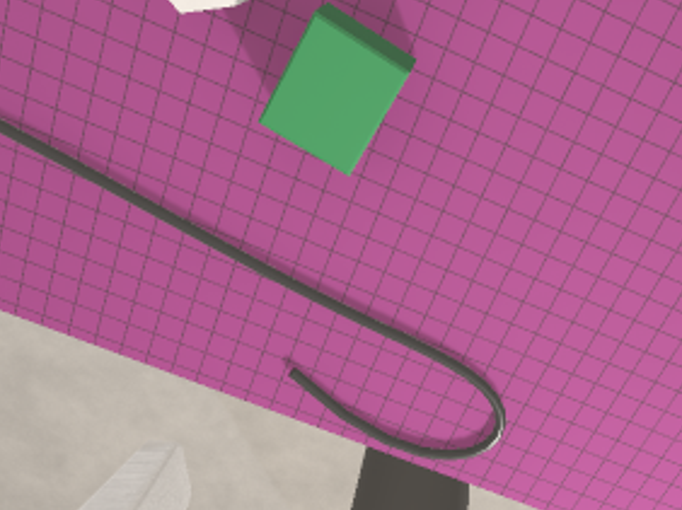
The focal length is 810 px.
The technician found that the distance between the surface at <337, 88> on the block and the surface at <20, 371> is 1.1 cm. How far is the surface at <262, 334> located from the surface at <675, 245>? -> 0.173 m
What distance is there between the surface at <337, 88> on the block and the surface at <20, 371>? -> It looks closer to 1.077 m, so I'd double-check that 1.1 cm.
